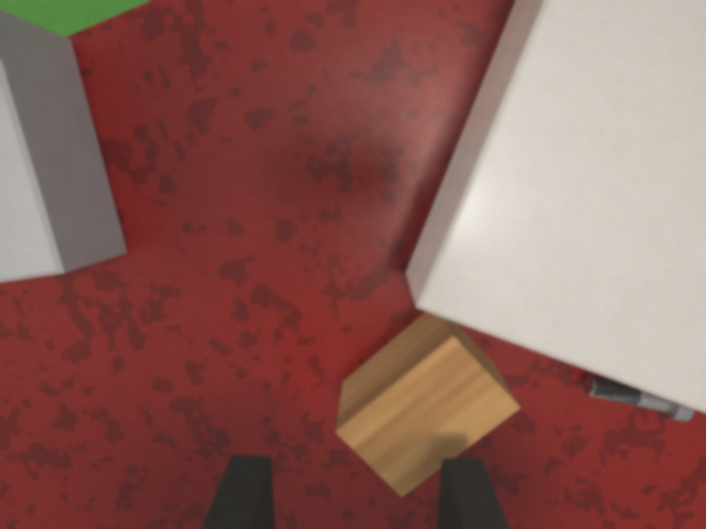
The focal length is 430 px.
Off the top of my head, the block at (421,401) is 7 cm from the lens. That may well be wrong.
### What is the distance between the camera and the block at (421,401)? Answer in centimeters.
9 cm.

